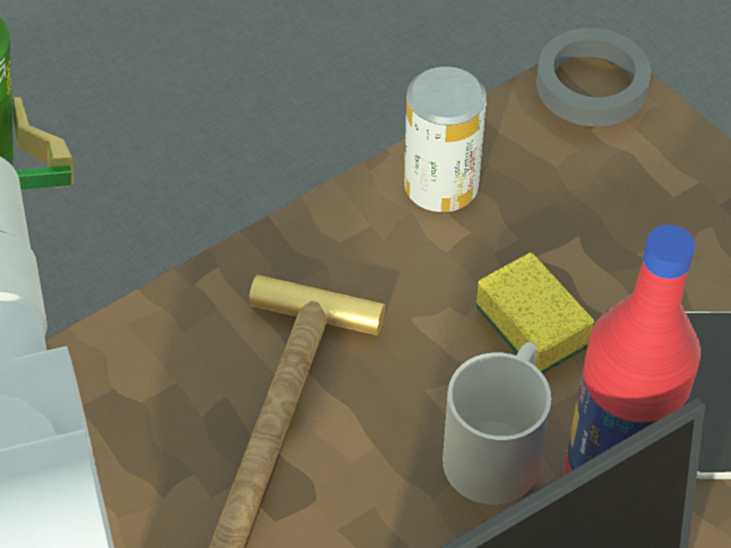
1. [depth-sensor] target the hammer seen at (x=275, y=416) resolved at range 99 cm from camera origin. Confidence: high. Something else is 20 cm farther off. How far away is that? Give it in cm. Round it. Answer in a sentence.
That would be 119 cm.
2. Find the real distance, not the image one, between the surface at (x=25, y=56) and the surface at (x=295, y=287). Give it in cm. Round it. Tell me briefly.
103 cm
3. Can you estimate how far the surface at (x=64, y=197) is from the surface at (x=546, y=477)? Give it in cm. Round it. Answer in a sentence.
It comes to 98 cm.
